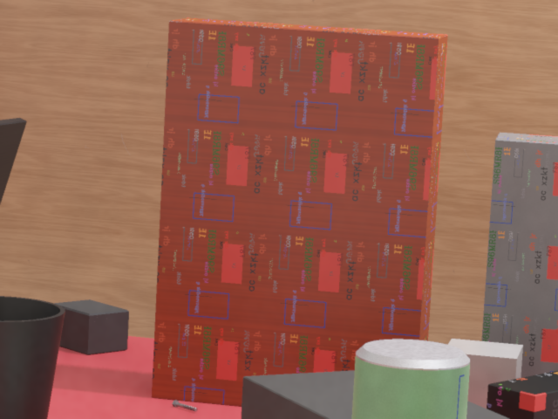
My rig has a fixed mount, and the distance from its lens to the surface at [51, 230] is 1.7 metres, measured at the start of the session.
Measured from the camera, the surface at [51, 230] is 1.7 metres away.
